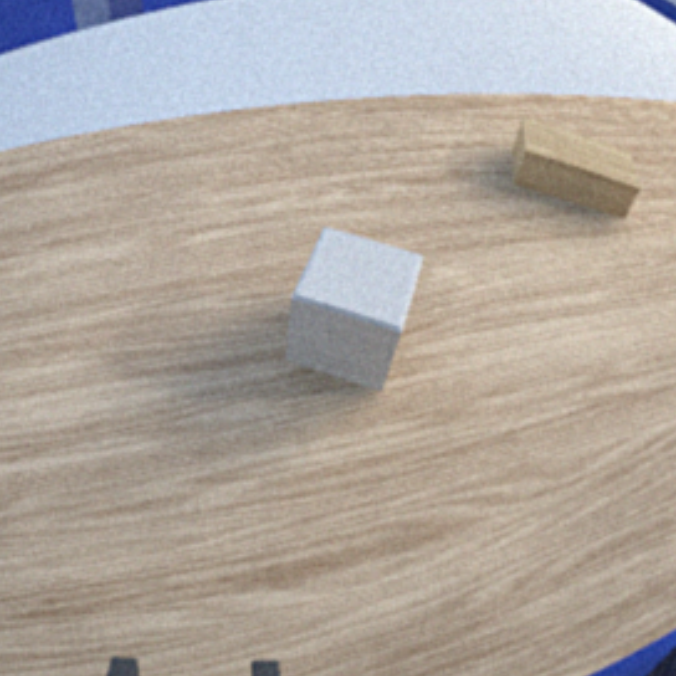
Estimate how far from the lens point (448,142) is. 36.5 cm
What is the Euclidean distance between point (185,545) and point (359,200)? 20.1 cm
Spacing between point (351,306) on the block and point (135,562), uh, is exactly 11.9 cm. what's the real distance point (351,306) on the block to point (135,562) 11.9 cm
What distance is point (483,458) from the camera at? 23.4 cm
